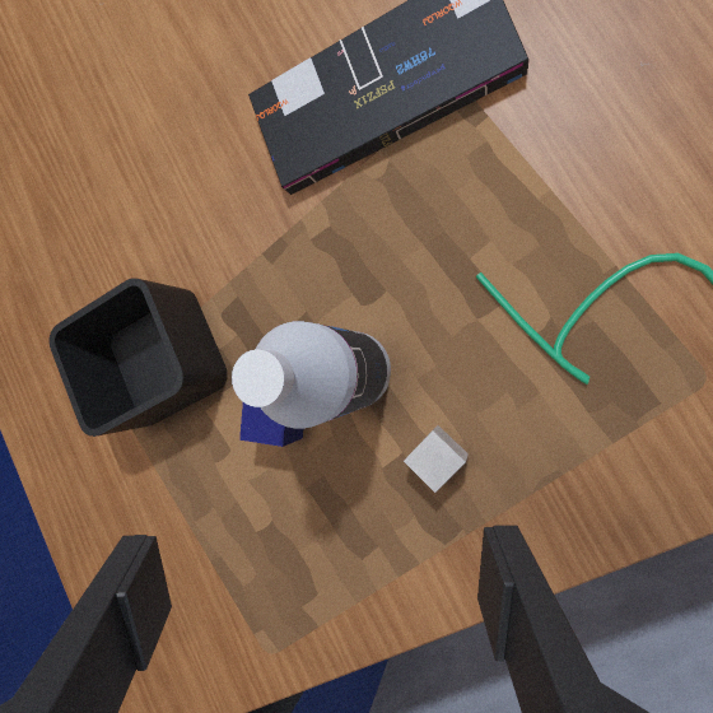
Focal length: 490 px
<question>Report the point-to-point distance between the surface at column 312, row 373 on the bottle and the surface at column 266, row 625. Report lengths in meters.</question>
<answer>0.295 metres</answer>
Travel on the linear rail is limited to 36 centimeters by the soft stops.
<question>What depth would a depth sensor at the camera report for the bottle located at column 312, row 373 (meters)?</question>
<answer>0.277 metres</answer>
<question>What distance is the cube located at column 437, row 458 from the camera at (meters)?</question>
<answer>0.369 metres</answer>
